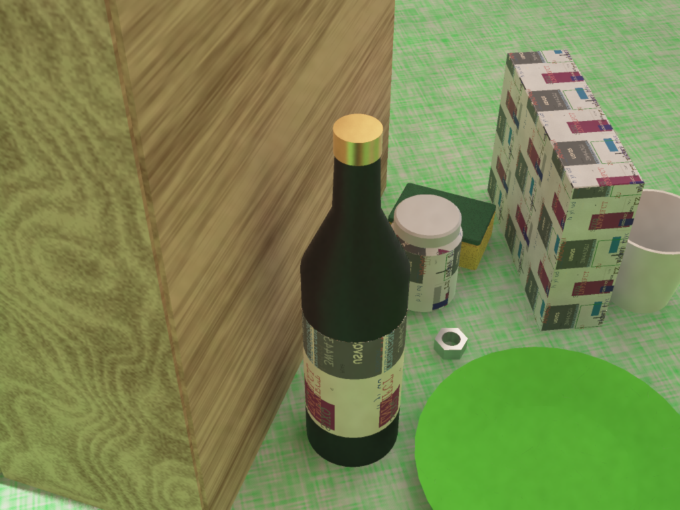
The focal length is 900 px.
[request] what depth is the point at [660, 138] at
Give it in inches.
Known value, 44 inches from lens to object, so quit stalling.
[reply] That's 44 inches.
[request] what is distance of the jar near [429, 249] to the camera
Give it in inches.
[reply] The camera is 33.1 inches from the jar near [429, 249].
